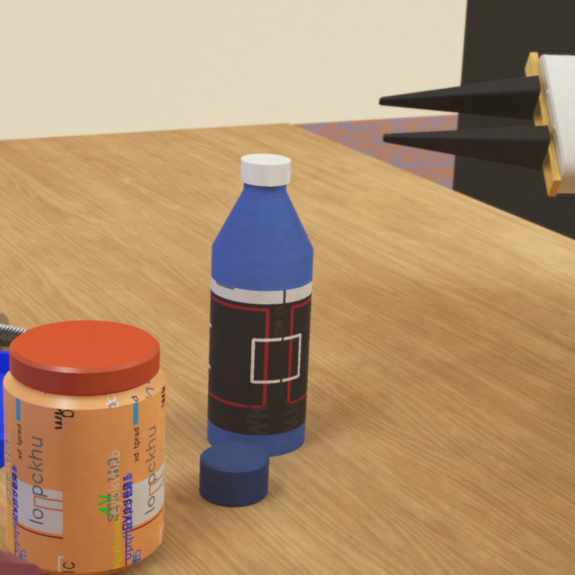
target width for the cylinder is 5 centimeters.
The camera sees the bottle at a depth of 88.1 centimeters.
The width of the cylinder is 3.9 centimeters.
